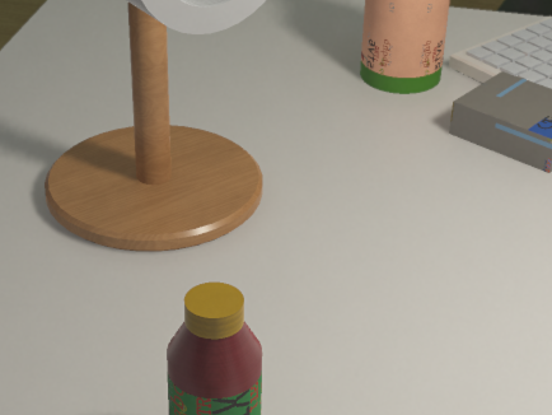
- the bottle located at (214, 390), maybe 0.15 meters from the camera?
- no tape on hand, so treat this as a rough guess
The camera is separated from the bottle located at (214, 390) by 0.61 meters.
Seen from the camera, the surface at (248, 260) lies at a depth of 0.82 meters.
